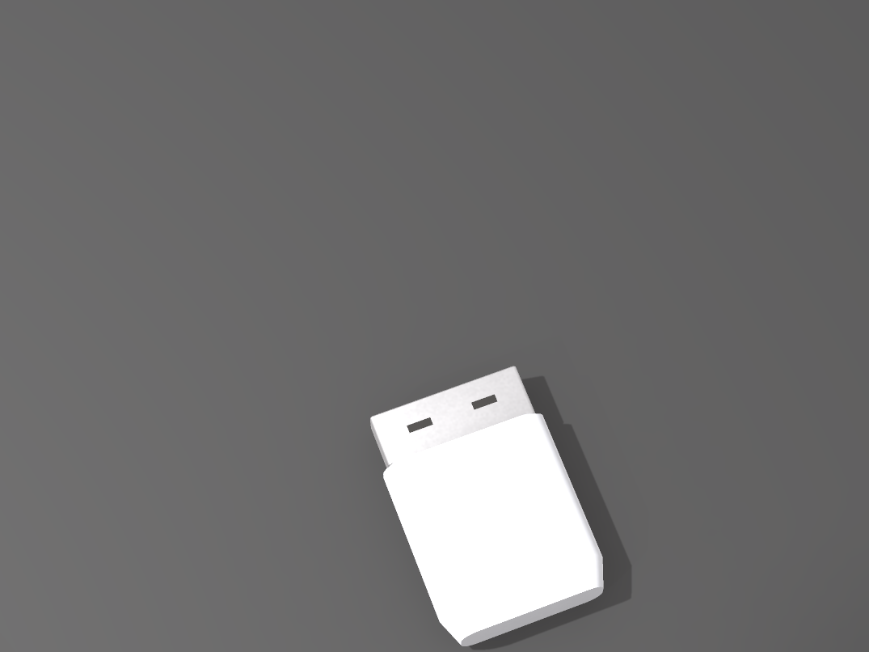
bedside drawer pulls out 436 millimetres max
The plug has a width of 35 millimetres.
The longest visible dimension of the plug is 51 millimetres.
